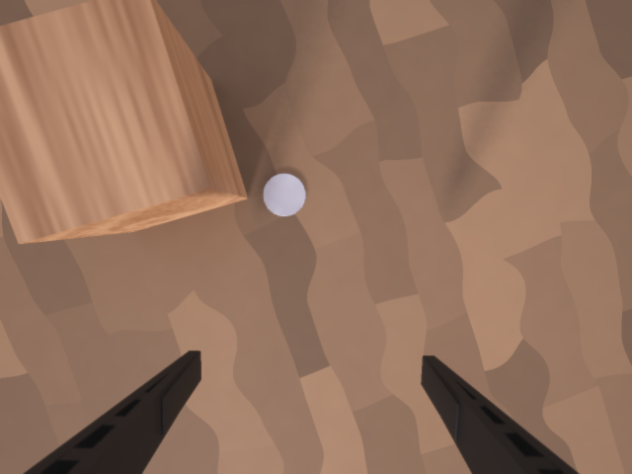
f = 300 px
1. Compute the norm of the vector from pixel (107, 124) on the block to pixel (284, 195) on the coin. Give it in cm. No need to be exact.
7cm
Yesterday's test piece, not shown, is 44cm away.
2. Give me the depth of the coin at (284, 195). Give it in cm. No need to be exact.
14cm
